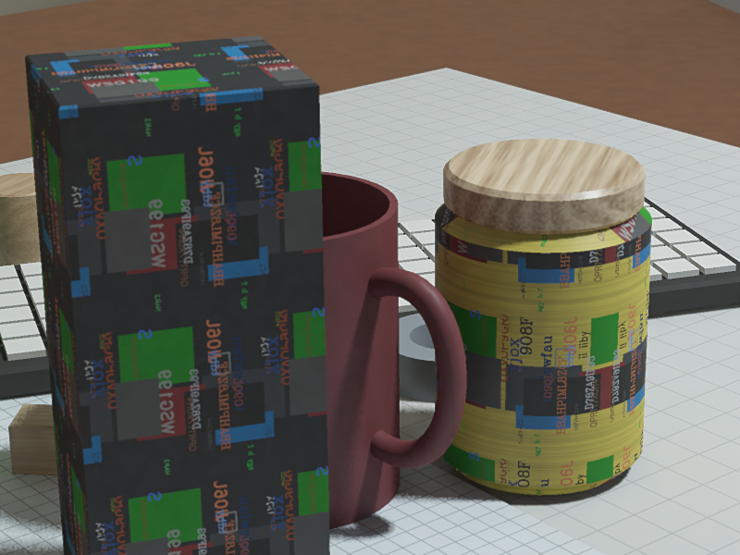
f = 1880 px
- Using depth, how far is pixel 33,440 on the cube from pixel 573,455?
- roughly 0.204 m
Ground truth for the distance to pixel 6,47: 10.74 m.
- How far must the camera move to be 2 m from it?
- That would be 8.74 m.
